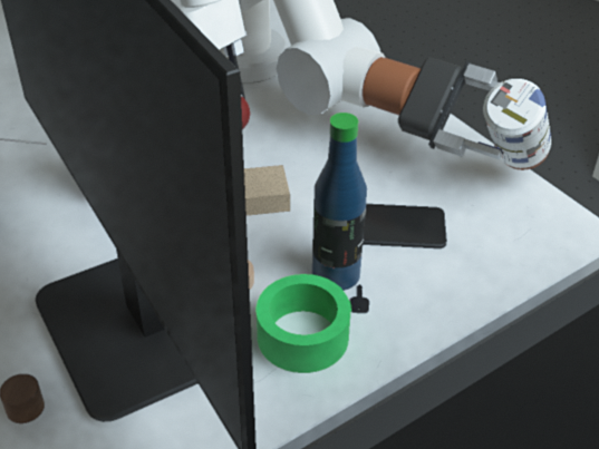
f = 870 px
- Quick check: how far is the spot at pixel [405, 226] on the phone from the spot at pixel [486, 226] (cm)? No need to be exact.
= 11
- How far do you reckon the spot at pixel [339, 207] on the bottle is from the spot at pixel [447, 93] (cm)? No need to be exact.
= 27
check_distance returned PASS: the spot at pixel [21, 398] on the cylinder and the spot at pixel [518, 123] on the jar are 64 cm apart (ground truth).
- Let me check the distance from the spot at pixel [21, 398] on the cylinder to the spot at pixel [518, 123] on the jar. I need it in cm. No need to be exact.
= 64
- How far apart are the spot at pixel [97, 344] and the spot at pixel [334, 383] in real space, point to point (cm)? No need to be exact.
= 27
